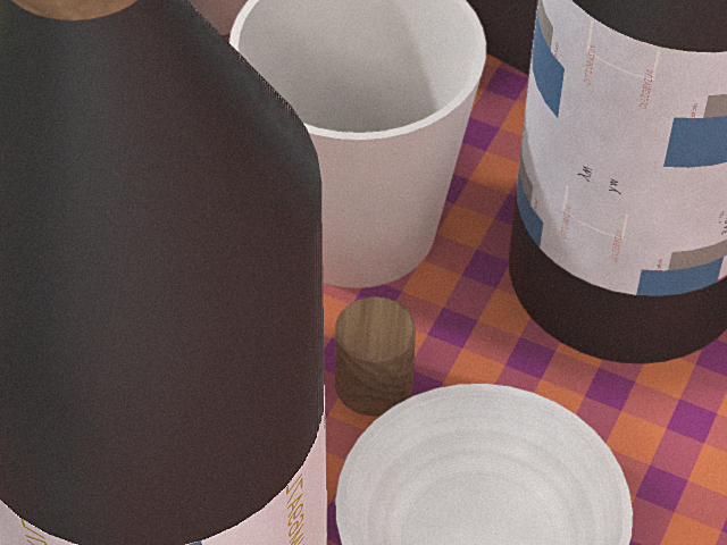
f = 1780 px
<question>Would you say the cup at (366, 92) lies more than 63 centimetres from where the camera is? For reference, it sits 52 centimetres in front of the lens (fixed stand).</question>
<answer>nope</answer>
